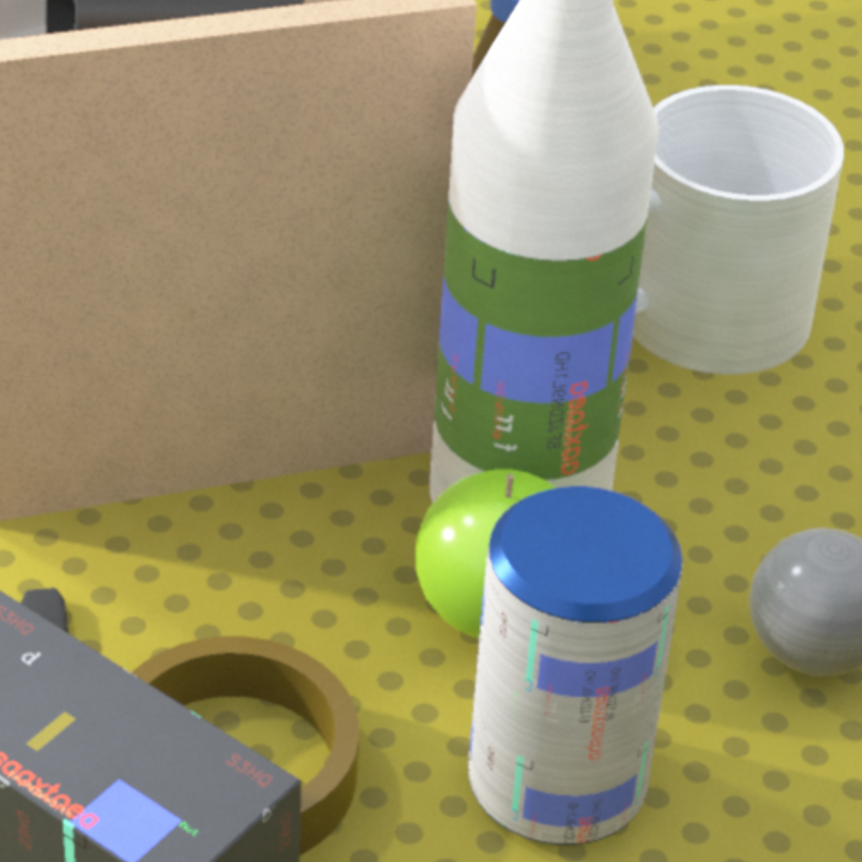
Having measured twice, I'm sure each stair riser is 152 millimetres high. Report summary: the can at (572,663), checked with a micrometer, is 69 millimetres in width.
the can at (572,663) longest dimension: 141 millimetres.
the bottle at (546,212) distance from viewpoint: 977 millimetres.
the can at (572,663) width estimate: 69 millimetres.
